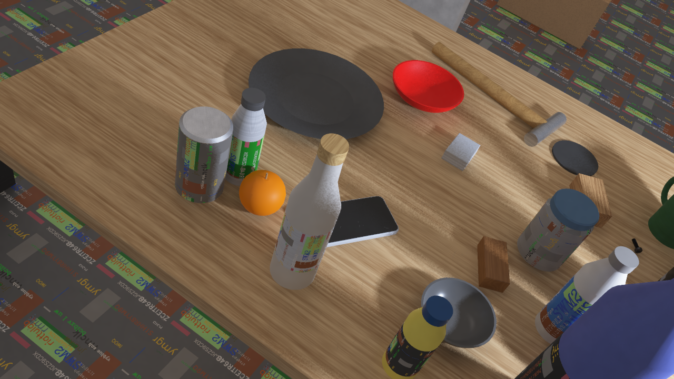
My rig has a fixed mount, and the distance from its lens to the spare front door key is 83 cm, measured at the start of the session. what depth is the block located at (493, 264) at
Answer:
83.8 cm
